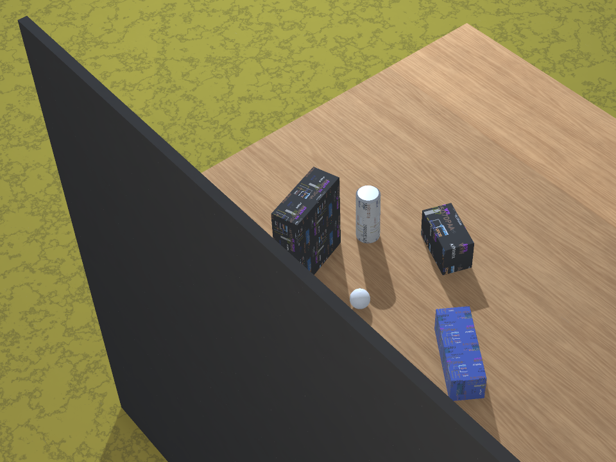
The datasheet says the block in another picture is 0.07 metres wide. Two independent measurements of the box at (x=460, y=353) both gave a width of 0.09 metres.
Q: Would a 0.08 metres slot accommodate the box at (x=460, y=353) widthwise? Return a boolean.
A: false
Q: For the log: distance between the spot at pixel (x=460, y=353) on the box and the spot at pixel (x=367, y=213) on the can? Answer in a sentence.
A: Going straight from the spot at pixel (x=460, y=353) on the box to the spot at pixel (x=367, y=213) on the can covers 0.45 metres.
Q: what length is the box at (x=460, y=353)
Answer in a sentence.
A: The overall length of the box at (x=460, y=353) works out to 0.22 metres.
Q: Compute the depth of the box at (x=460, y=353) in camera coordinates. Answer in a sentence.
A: Seen from the camera, the box at (x=460, y=353) lies at a depth of 2.59 metres.
